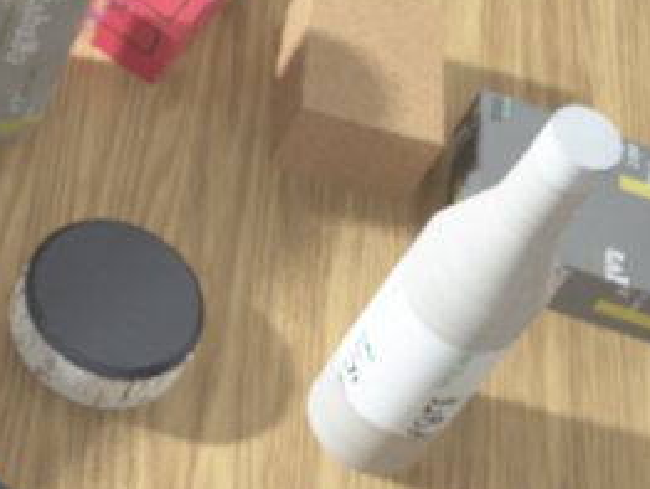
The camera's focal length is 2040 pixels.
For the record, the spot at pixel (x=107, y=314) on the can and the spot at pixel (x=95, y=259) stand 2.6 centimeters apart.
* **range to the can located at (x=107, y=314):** 82.3 centimeters
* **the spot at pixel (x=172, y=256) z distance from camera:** 85 centimeters
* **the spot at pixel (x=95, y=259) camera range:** 83.5 centimeters
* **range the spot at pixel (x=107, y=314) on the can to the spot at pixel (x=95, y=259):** 2.6 centimeters
